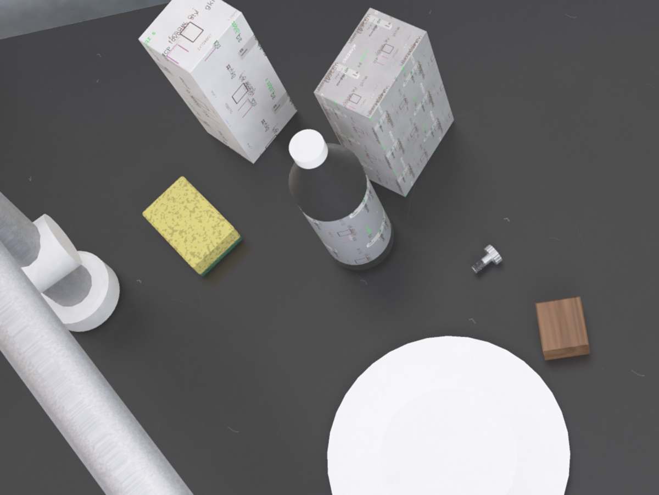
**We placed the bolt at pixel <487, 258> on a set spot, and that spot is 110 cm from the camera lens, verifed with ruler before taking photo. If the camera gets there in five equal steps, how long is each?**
22 cm

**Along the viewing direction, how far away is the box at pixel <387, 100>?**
101.9 cm

